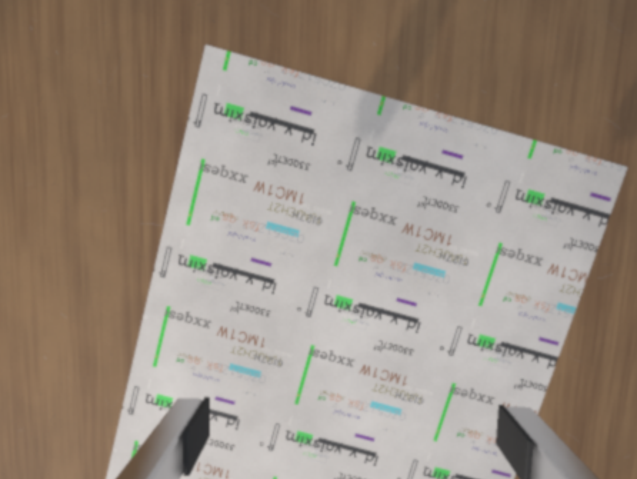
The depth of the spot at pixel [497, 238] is 20.2 centimeters.
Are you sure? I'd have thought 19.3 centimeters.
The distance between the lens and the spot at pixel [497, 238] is 20.2 centimeters.
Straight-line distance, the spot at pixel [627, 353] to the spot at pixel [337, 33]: 21.5 centimeters.
